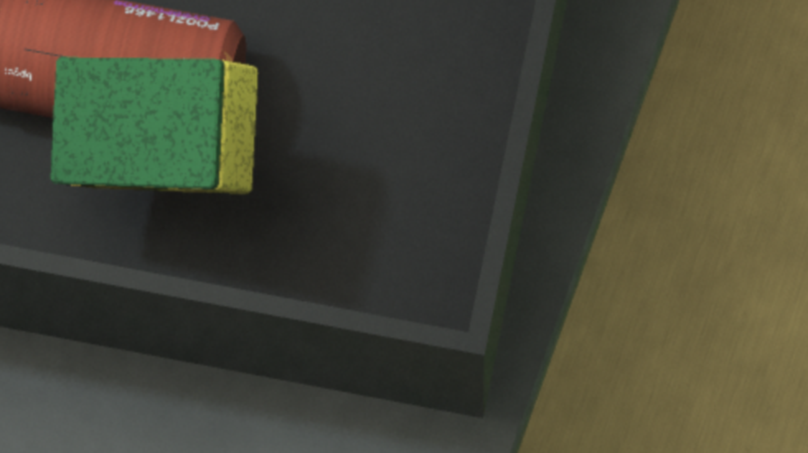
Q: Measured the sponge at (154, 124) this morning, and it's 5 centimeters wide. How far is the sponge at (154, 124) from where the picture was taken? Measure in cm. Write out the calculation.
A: Physical size ~ 5.0 cm (from the question)
Opposite edges: (151, 190), (156, 58)
Size in the image = sqrt((156 - 151)**2 + (190 - 58)**2) = 132 px
Focal length ~ 3170 px
Depth = focal length * physical size / size in the image = 3170 * 5.0 / 132 = 120.1 cm
